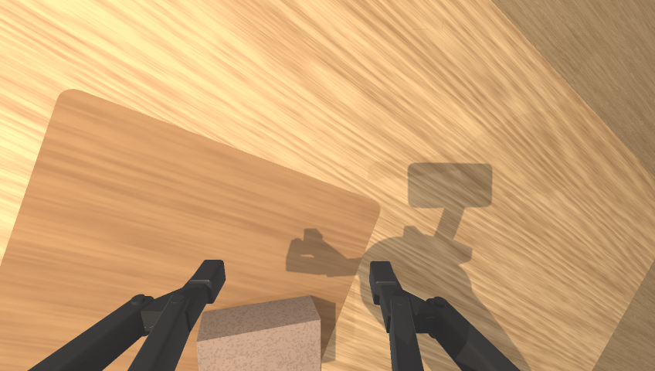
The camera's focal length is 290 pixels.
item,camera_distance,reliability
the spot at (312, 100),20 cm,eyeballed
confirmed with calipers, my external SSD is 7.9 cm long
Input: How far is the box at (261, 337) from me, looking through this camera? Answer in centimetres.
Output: 23.9
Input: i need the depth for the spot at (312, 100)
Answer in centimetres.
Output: 26.5
